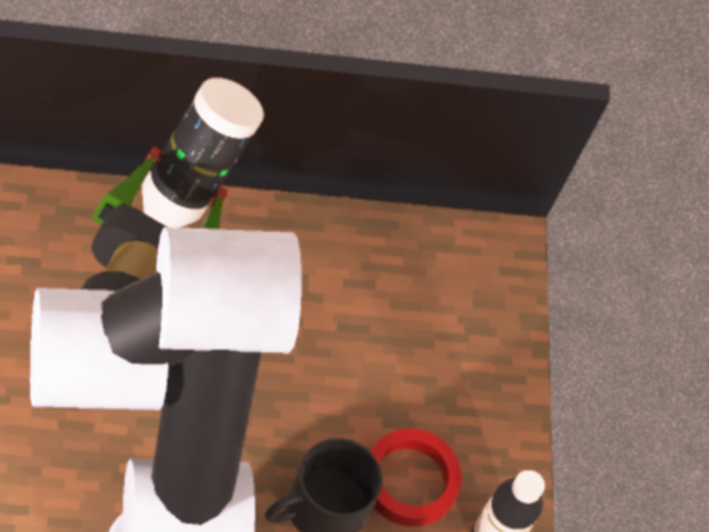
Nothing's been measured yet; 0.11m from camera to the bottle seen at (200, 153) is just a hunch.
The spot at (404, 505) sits 2.7m from the camera.
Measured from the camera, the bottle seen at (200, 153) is 2.55m away.
